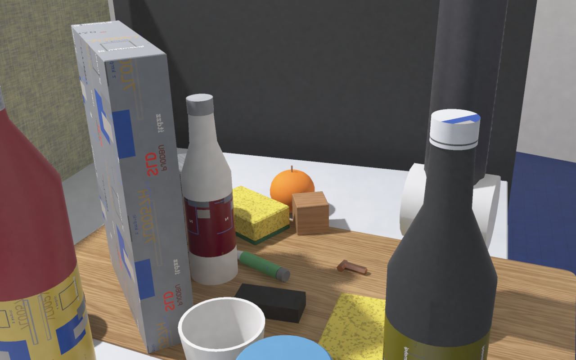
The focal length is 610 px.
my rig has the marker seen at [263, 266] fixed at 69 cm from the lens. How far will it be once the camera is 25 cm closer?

44 cm

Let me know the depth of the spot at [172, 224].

53.7 cm

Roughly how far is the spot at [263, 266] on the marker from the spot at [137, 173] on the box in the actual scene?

23.3 cm

